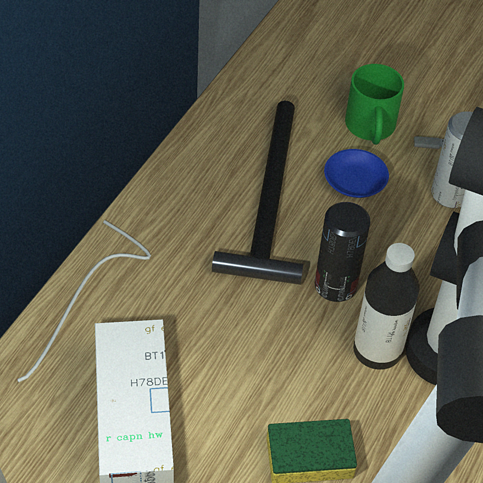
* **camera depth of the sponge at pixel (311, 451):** 131 centimetres.
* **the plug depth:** 165 centimetres.
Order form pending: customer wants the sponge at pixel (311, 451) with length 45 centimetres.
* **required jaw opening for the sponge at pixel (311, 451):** 7 centimetres.
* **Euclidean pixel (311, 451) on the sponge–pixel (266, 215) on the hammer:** 34 centimetres.
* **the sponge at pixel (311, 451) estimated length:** 9 centimetres.
